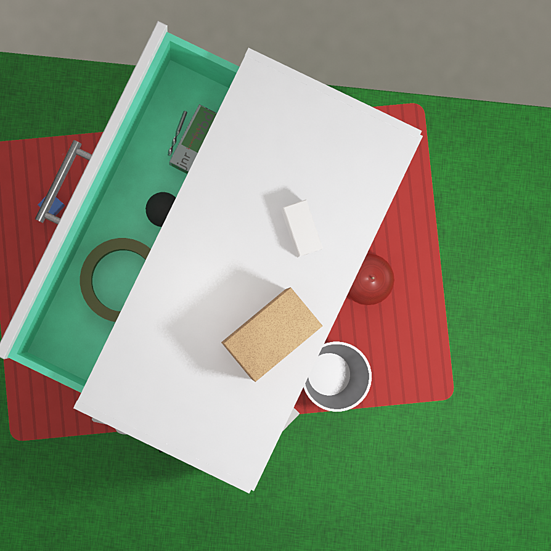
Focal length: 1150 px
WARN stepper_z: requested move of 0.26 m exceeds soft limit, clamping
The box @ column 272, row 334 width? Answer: About 0.06 m.
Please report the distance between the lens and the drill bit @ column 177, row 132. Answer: About 1.42 m.
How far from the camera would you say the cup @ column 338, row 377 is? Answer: About 1.56 m.
